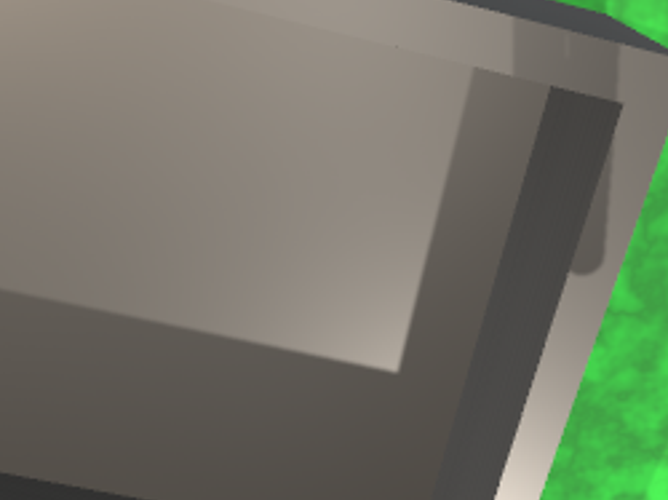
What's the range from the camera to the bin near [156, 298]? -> Roughly 0.175 m
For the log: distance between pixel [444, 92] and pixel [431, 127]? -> Roughly 0.006 m
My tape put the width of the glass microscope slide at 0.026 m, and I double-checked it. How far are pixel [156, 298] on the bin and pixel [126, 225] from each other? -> Roughly 0.015 m
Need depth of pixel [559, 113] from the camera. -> Roughly 0.141 m
